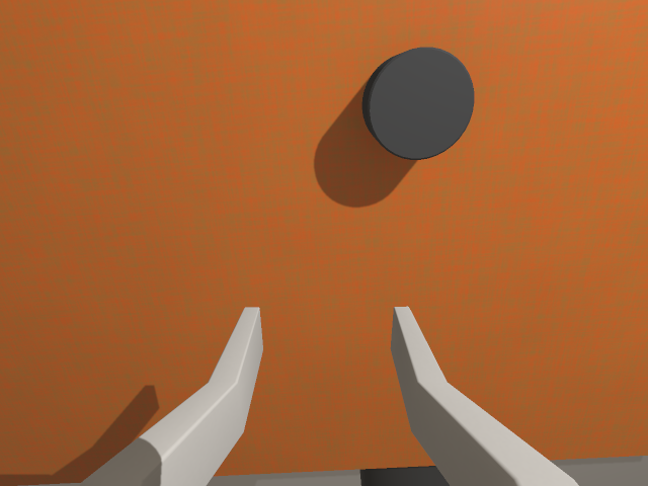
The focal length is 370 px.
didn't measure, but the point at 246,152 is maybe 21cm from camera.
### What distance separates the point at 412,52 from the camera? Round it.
12cm

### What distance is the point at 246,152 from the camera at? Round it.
16cm

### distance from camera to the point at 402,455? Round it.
23cm

